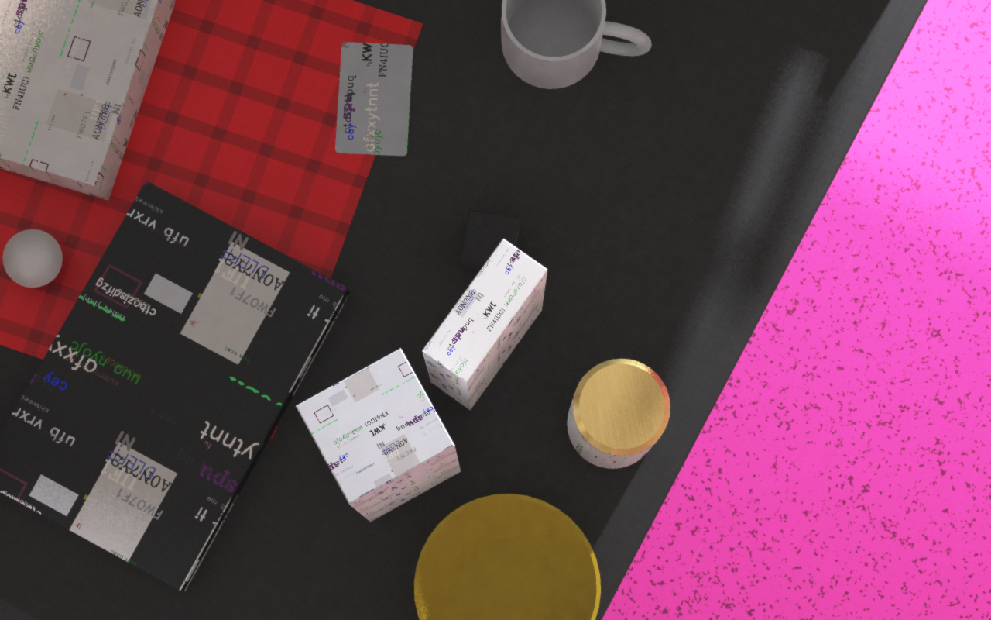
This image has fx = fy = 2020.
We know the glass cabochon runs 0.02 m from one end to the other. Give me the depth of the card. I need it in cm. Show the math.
Real span ≈ 8.6 cm
Opposite edges: (370, 154), (377, 43)
Apparent span = √((377 - 370)² + (154 - 43)²) = 111 px
Distance = focal length · real span / apparent span = 2020 · 8.6 / 111 = 156.5 cm
